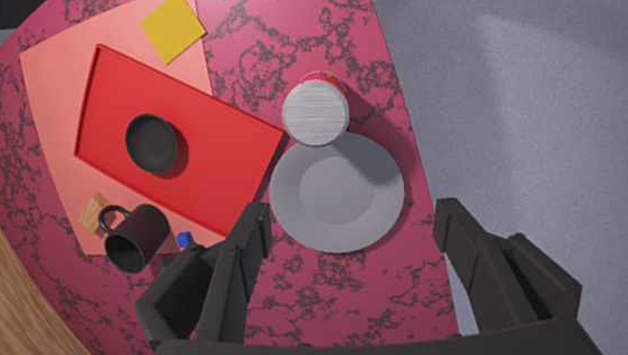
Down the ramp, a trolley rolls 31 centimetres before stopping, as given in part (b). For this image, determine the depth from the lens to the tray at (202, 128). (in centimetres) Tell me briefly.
It's 46.1 centimetres away.

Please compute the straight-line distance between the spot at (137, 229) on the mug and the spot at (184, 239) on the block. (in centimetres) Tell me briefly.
They're about 8.2 centimetres apart.

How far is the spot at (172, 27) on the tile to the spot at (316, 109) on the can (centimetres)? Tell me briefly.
About 25.1 centimetres apart.

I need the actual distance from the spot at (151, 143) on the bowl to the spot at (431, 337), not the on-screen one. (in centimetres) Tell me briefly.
Just about 60.9 centimetres.

